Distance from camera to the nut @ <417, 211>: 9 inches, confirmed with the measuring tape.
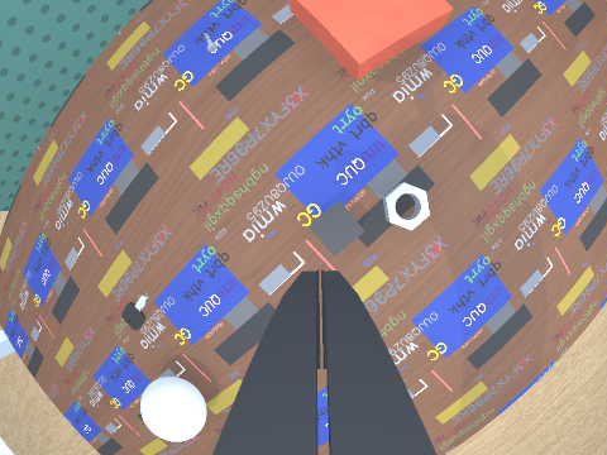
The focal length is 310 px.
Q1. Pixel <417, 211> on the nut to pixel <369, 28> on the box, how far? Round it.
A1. About 6 inches

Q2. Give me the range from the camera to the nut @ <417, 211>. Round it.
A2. 9 inches

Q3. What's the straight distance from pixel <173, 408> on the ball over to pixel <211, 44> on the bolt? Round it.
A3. About 13 inches

